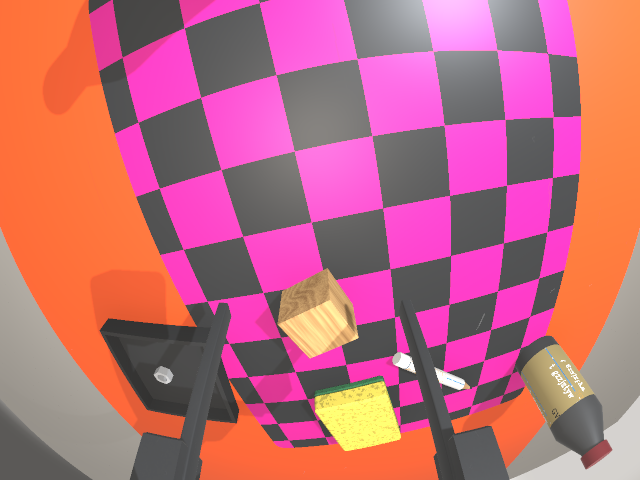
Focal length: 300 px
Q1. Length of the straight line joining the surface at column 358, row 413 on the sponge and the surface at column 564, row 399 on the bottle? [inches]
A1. 7.7

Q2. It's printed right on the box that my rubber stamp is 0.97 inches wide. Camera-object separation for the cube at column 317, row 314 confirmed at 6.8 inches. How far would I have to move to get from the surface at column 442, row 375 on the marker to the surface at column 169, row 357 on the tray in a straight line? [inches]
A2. 9.9

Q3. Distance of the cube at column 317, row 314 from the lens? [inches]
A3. 6.8

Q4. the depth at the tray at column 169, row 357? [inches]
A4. 9.4

